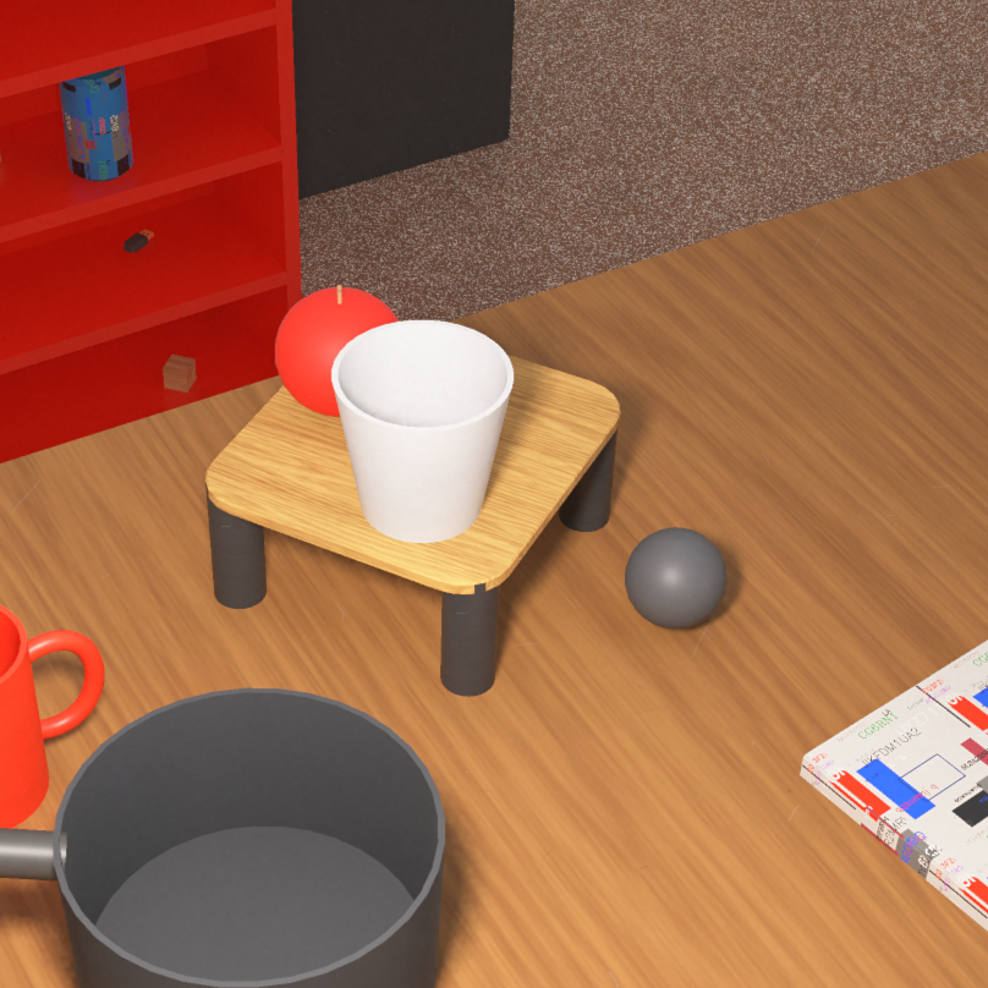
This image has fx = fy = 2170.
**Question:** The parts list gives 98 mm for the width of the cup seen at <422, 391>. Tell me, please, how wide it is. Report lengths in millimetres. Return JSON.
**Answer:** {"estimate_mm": 98}

